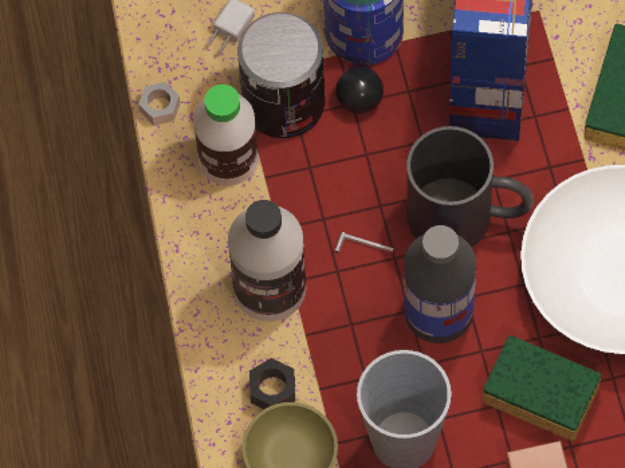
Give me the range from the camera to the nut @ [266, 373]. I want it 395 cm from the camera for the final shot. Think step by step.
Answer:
Real size ≈ 3.8 cm
Endpoints: (250, 383), (294, 383)
Size in the image = 294 - 250 = 44 px
Focal length ≈ 3370 px
Distance = focal length * real size / size in the image = 3370 * 3.8 / 44 = 291.0 cm
